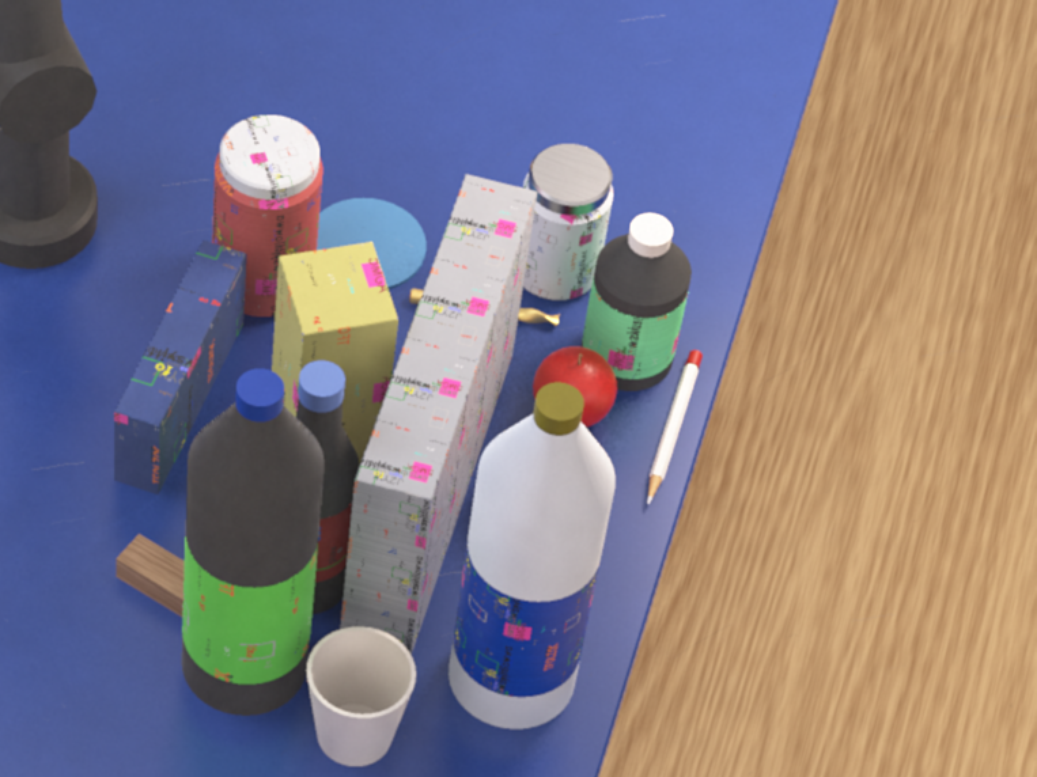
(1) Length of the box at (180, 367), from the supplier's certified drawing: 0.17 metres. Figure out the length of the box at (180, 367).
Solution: 0.17 metres
